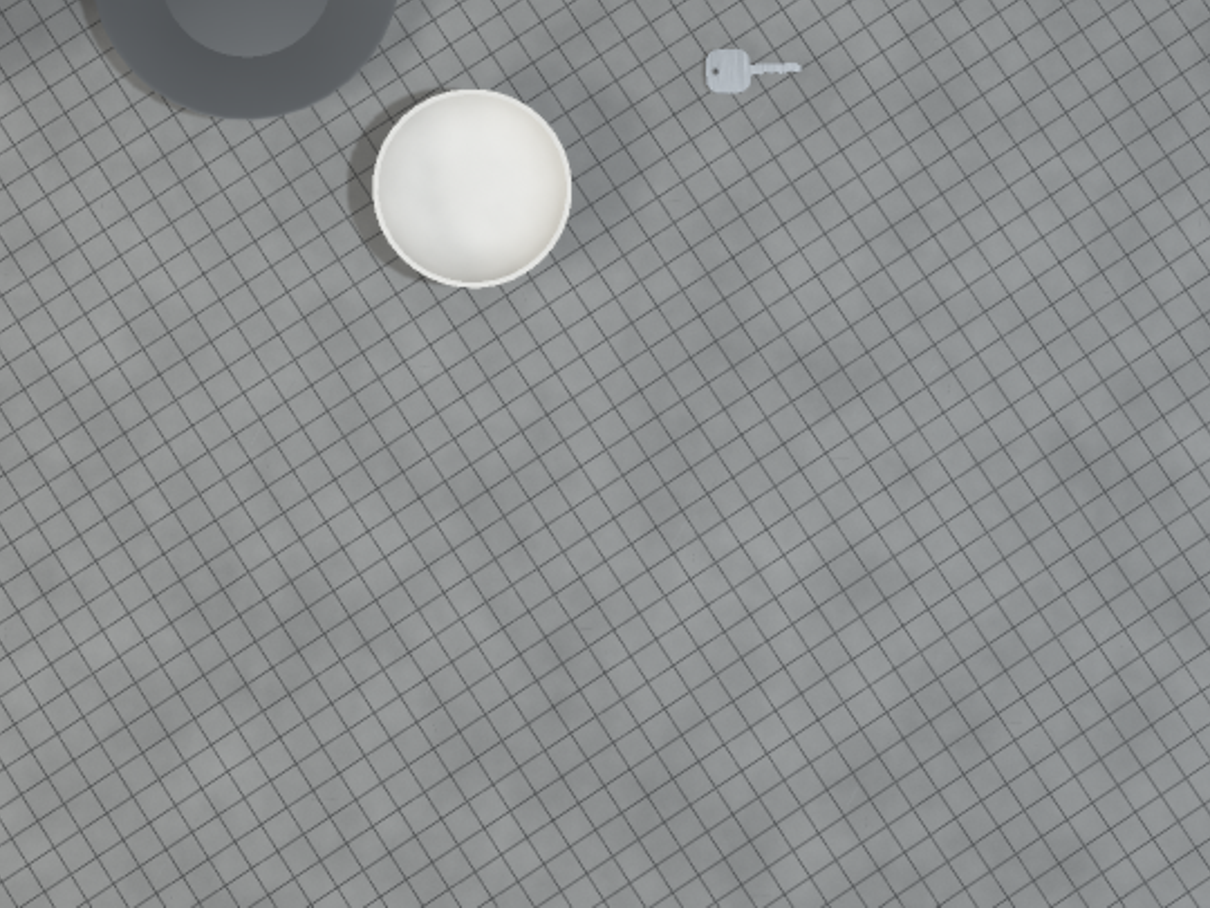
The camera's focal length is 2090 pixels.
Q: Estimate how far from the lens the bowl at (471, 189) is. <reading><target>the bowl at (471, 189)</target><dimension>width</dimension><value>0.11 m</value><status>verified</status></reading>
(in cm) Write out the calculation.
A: Physical size ≈ 11.0 cm, as given
Edges: (373, 188), (570, 188)
Size in the image = 570 − 373 = 197 px
Depth = focal length × physical size ÷ size in the image = 2090 × 11.0 ÷ 197 = 116.7 cm
